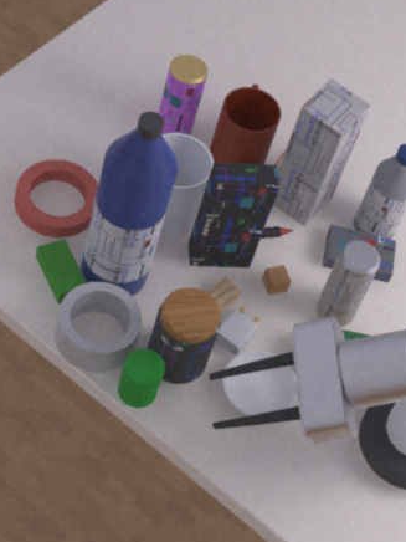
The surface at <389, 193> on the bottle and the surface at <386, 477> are 0.38m apart.
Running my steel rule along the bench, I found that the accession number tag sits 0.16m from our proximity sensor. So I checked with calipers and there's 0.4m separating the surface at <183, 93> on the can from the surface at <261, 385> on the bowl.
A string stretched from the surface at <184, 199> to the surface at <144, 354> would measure 0.22m.
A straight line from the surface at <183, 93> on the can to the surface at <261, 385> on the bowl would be 0.4m long.
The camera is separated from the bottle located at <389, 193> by 1.87m.
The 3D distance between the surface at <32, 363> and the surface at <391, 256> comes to 0.91m.
